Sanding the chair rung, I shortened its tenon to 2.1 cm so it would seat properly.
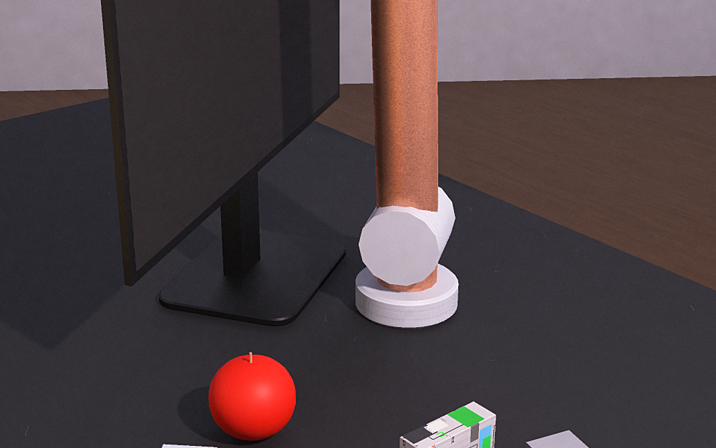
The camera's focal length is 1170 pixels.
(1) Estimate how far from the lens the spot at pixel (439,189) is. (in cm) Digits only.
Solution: 132.6
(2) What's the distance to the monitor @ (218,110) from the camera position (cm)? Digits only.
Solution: 122.6
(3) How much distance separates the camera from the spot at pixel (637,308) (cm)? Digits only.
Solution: 134.4
